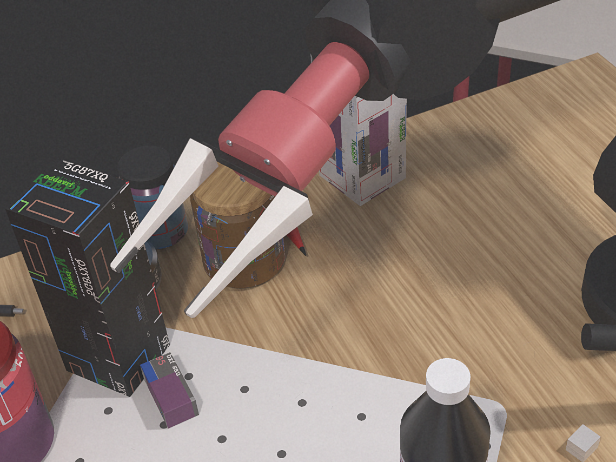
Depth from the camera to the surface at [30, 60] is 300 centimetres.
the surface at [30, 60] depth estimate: 300 centimetres
